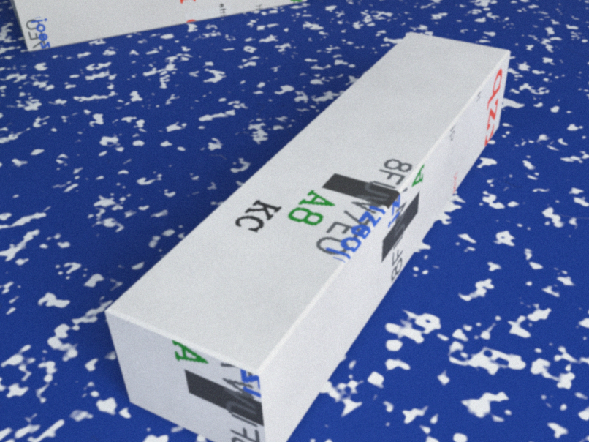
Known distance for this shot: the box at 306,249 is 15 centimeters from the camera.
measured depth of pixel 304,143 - 18.5 centimeters
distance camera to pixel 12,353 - 16.9 centimeters
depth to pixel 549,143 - 23.6 centimeters
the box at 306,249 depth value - 15 centimeters
